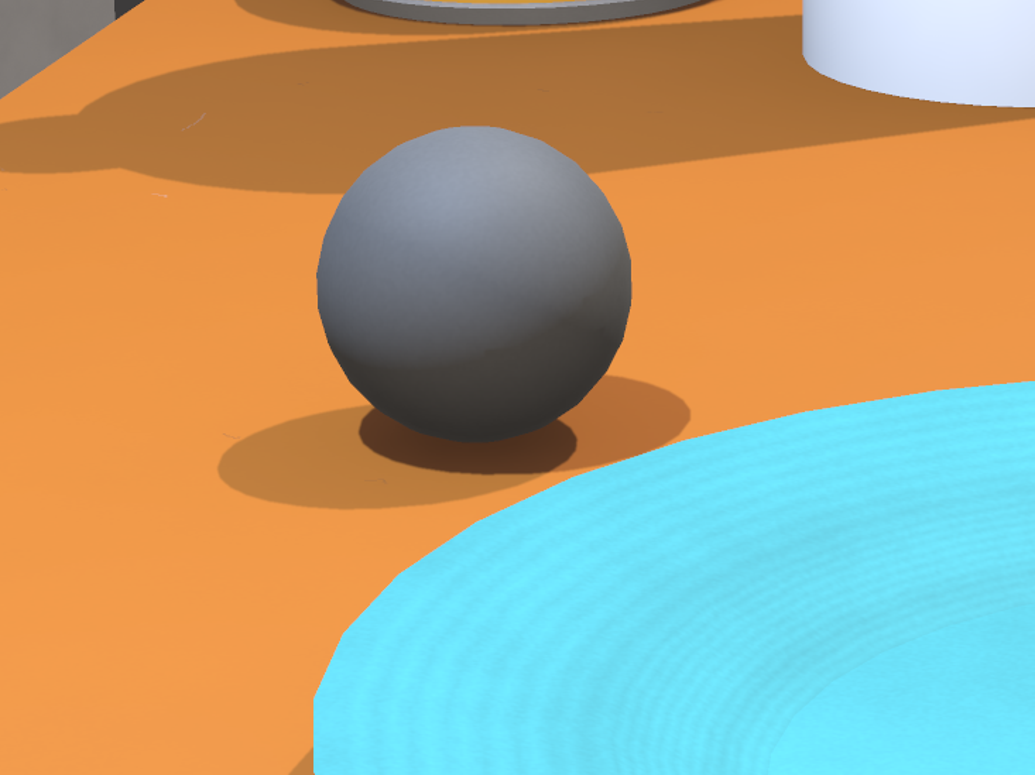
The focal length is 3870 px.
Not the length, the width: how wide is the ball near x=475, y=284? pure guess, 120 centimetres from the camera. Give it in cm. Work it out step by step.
Depth ≈ 48.1 cm
Opposite edges: (316, 284), (630, 284)
Size in the image = 630 - 316 = 314 px
Physical size = depth * size in the image / focal length = 48.1 * 314 / 3870 = 3.9 cm
